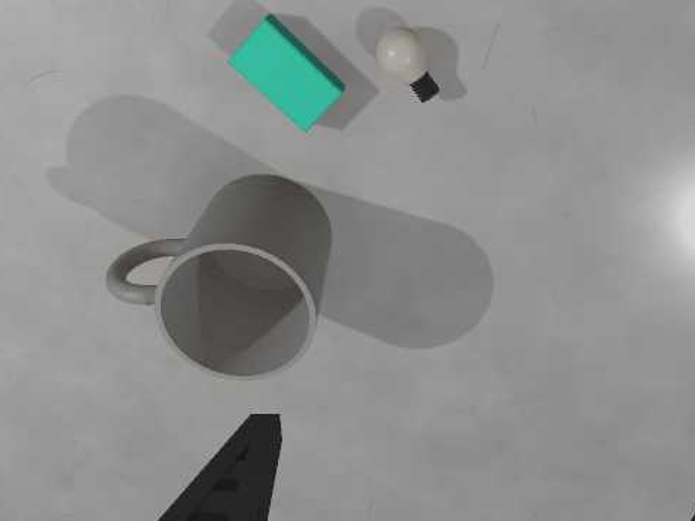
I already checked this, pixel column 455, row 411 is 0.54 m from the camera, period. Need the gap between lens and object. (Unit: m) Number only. 0.54
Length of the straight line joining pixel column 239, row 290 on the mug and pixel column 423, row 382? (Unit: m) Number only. 0.167
